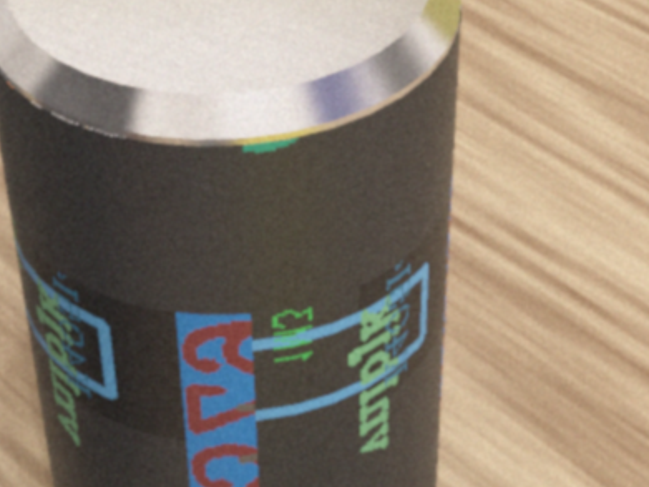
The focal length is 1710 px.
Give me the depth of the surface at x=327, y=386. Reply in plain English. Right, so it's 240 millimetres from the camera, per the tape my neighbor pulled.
In camera coordinates, the surface at x=327, y=386 has a depth of 240 millimetres.
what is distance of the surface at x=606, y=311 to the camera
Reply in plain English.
The camera sees the surface at x=606, y=311 at a depth of 357 millimetres.
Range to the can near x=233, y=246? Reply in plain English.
Relative to the camera, the can near x=233, y=246 sits at a depth of 220 millimetres.
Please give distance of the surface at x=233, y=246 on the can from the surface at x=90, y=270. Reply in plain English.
In the real scene, the surface at x=233, y=246 on the can and the surface at x=90, y=270 are separated by 22 millimetres, point to point.
